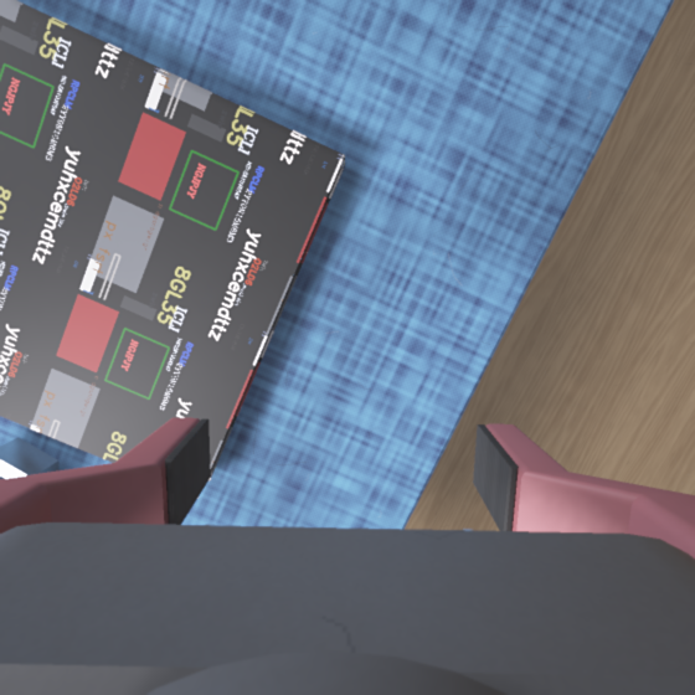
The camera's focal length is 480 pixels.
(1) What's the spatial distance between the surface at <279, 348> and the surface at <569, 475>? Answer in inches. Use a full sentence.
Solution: The Euclidean distance from the surface at <279, 348> to the surface at <569, 475> measures 6 in.
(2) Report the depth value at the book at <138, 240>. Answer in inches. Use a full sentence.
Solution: The depth of the book at <138, 240> is 8 in.
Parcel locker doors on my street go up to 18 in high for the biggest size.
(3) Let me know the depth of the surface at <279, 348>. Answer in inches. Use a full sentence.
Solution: The z-distance from the camera to the surface at <279, 348> is 9 in.
